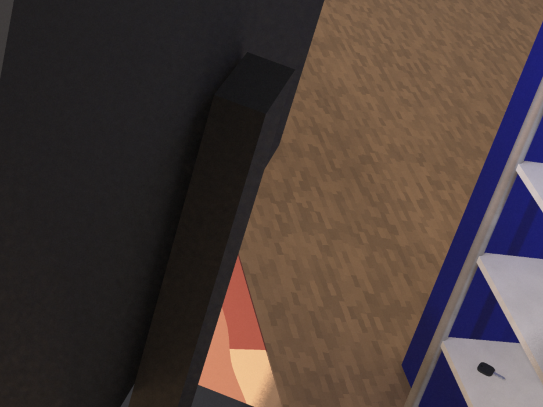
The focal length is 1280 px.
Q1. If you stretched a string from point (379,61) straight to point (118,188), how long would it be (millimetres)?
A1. ~3331 millimeters.

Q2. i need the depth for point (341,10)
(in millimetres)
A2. ~3997 millimeters.

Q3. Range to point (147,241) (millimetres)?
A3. ~556 millimeters.

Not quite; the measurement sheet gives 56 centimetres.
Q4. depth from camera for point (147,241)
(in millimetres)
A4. 560 millimeters.

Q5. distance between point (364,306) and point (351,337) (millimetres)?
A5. ~120 millimeters.

